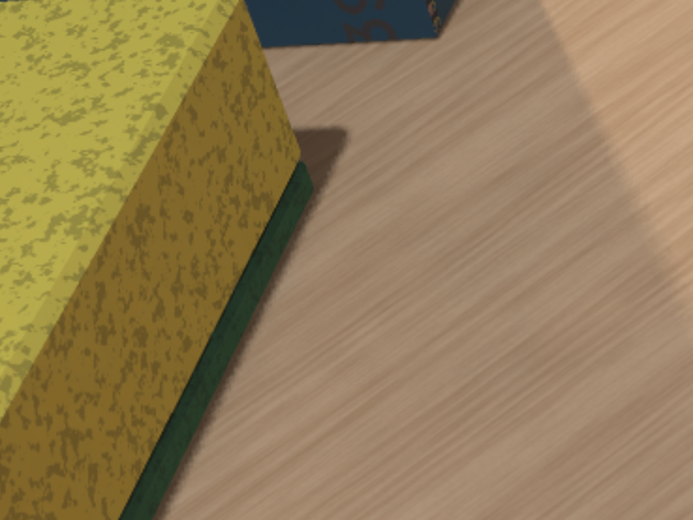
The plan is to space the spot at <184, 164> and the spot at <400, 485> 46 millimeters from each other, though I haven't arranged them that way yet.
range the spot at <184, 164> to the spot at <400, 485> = 58 millimeters
